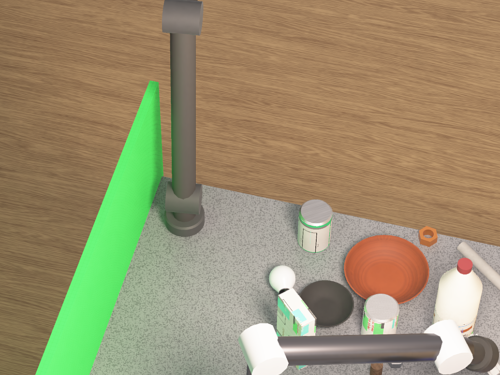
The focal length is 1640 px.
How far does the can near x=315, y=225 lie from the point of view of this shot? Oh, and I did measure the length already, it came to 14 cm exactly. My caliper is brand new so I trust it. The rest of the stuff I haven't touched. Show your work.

Physical size ≈ 14.0 cm (as stated)
Edges: (313, 252), (316, 199)
Apparent size = √((316 - 313)² + (252 - 199)²) = 53 px
Depth = focal length · physical size / apparent size = 1640 · 14.0 / 53 = 433.2 cm
